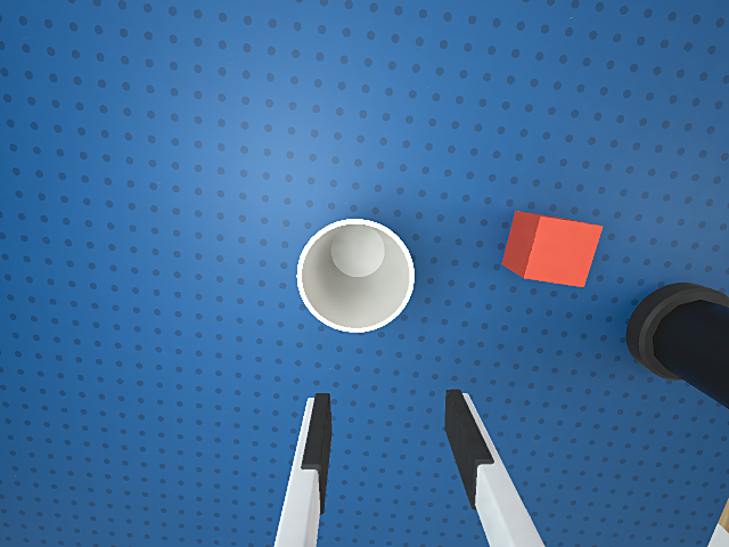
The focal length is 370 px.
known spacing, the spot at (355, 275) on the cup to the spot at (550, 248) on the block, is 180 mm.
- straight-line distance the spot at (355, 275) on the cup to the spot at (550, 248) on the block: 180 mm
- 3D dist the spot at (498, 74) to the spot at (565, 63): 60 mm
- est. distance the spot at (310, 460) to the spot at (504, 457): 387 mm
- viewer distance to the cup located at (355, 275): 380 mm
